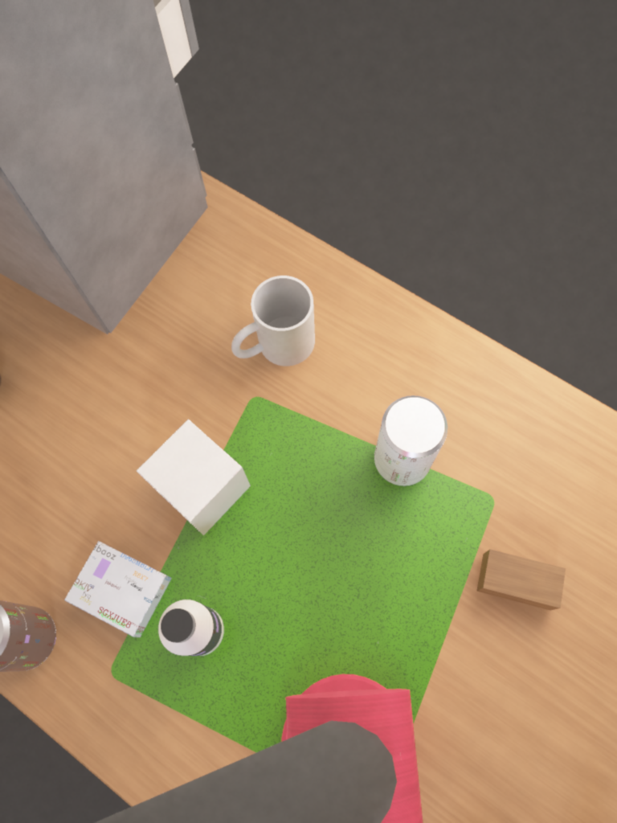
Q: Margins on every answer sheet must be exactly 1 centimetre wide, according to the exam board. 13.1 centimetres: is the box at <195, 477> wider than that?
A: No.
